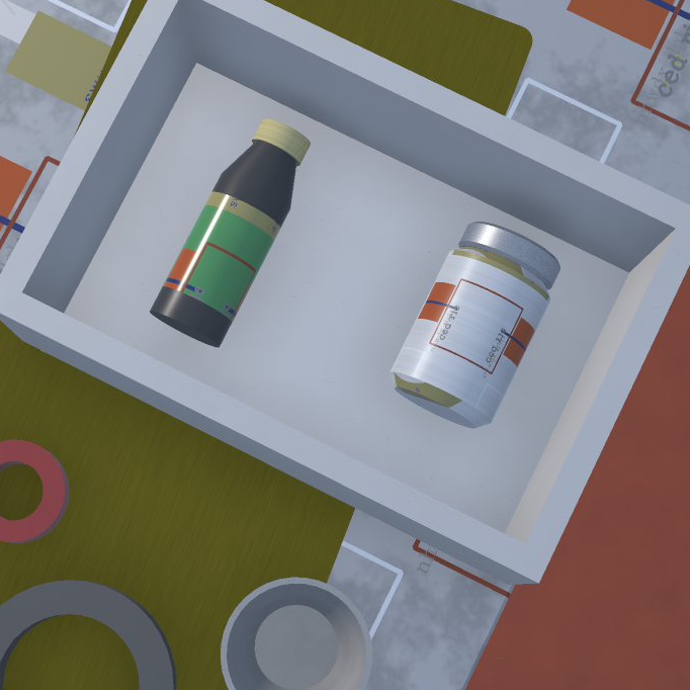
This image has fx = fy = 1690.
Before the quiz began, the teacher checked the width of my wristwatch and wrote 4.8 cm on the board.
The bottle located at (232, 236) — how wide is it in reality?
It's about 4.2 cm across.
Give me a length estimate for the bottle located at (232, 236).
around 12.7 cm
